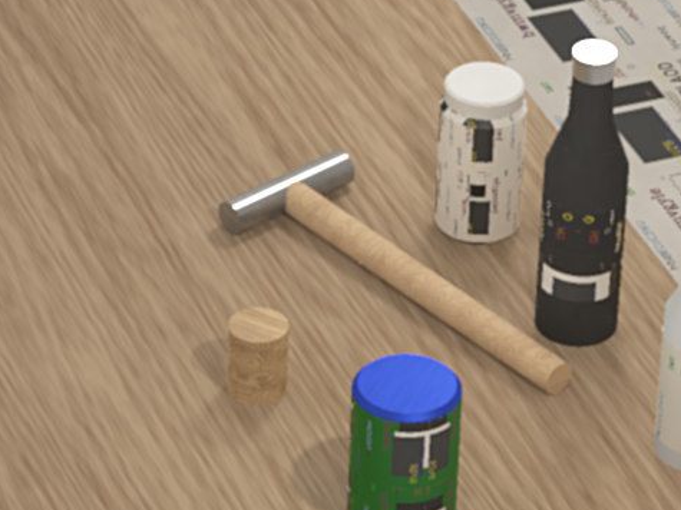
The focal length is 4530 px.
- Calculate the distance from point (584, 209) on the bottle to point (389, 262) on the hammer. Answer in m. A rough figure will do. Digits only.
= 0.2
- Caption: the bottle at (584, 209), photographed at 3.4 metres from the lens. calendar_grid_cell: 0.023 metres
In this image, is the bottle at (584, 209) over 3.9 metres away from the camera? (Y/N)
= N
